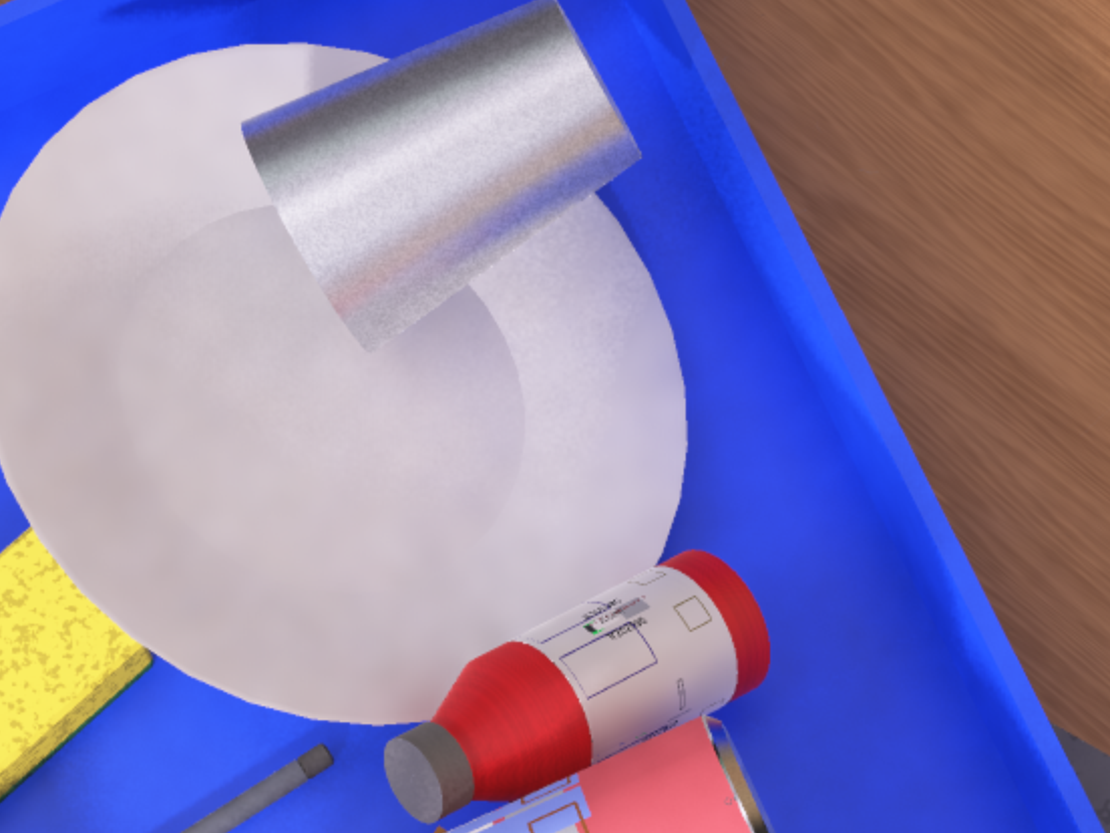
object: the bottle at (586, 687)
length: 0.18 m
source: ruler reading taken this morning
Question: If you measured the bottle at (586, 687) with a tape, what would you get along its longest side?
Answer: 0.18 m.

